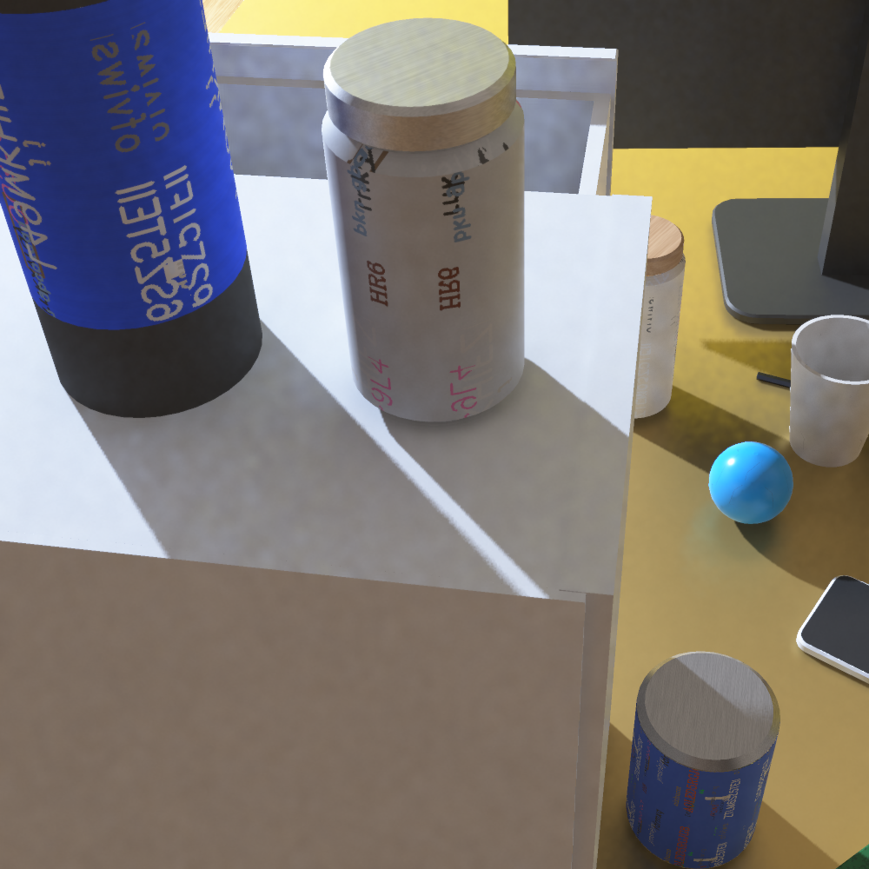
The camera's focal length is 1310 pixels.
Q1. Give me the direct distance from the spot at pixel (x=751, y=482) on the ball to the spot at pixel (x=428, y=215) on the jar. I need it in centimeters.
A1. roughly 54.7 centimeters

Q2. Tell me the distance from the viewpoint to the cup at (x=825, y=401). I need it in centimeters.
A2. roughly 89.8 centimeters

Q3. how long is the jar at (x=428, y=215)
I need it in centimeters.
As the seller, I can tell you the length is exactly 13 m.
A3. 13 m can't be right. It looks like about 12.8 centimeters.

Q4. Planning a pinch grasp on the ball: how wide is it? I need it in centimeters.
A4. roughly 5.5 centimeters

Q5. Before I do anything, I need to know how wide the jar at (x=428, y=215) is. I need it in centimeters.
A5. roughly 5.9 centimeters

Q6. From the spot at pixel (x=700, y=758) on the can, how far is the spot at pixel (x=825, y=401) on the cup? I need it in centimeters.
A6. roughly 33.2 centimeters

